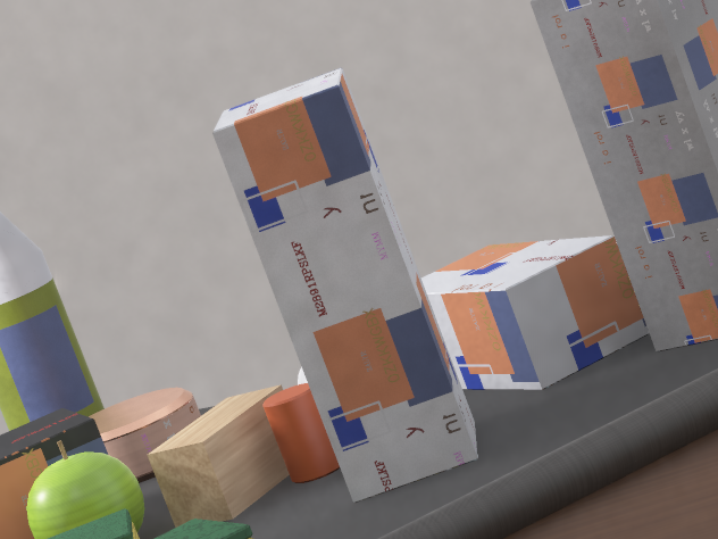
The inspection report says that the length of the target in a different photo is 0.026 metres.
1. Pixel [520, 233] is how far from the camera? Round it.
It's about 4.7 metres away.
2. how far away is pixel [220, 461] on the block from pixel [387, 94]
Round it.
It's about 3.2 metres.
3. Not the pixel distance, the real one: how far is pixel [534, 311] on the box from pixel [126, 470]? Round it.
~0.2 metres
